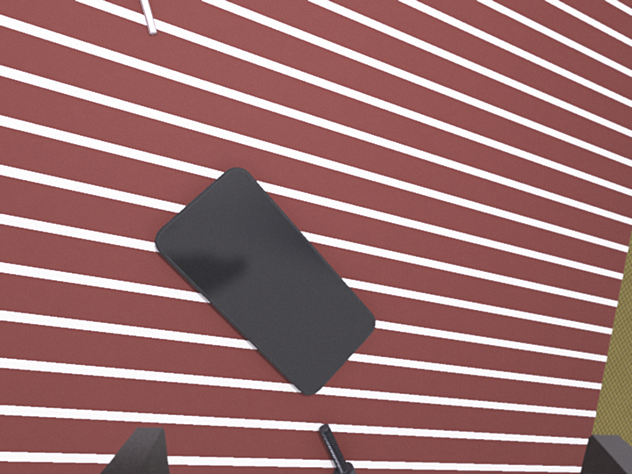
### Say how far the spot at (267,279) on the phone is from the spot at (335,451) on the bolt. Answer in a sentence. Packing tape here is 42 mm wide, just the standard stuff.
The distance from the spot at (267,279) on the phone to the spot at (335,451) on the bolt is 134 mm.

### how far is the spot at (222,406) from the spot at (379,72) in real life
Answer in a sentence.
As the crow flies, the spot at (379,72) to the spot at (222,406) is 258 mm.

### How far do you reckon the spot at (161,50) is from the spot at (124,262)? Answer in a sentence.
The distance from the spot at (161,50) to the spot at (124,262) is 131 mm.

